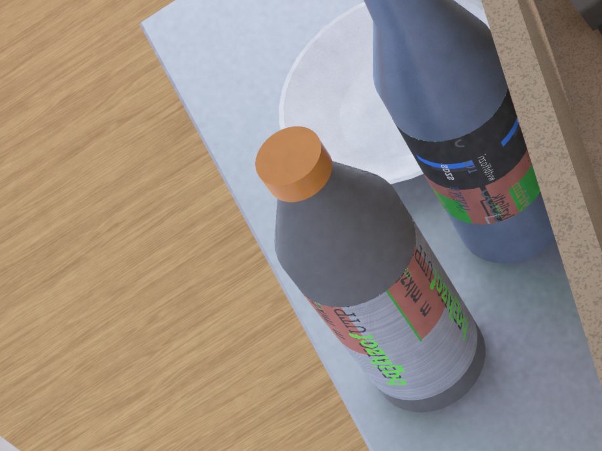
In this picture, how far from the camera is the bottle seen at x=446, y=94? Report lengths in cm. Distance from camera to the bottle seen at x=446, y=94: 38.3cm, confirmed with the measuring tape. 38.3 cm.
